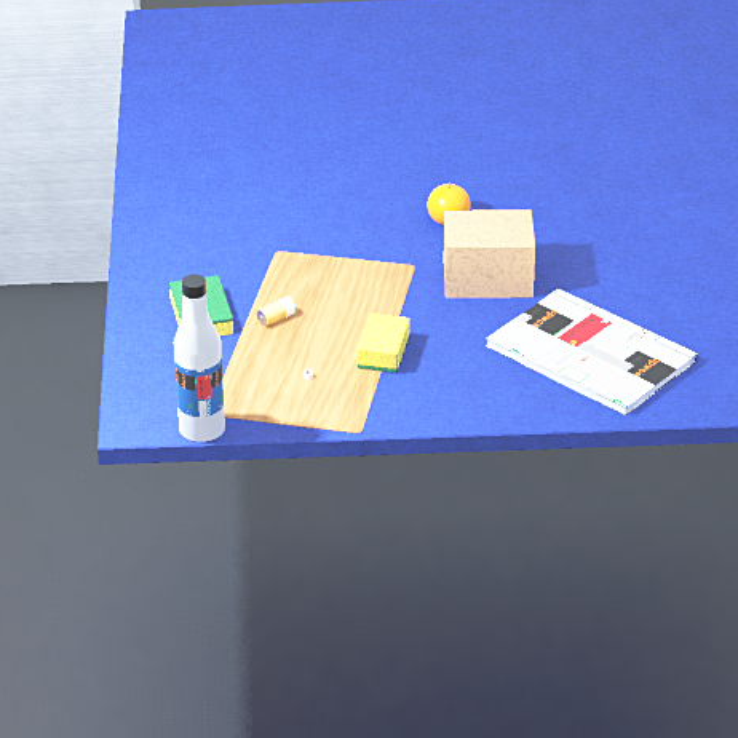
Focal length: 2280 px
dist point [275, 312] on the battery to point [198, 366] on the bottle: 1 ft
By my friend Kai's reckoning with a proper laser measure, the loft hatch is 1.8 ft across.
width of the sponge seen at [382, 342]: 0.2 ft
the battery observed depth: 10.3 ft
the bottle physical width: 0.2 ft
